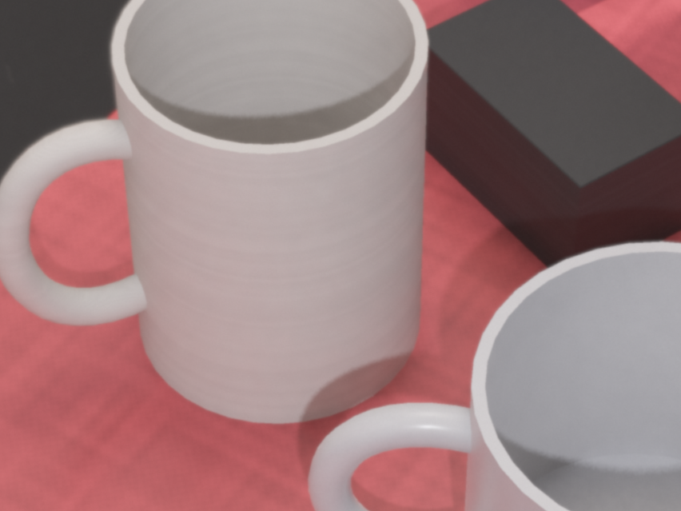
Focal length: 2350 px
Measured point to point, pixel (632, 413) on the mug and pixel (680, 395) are 1.4 cm apart.
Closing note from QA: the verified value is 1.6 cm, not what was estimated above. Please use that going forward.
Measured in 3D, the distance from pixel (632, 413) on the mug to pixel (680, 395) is 1.6 cm.
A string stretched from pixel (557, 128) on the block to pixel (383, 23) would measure 7.6 cm.
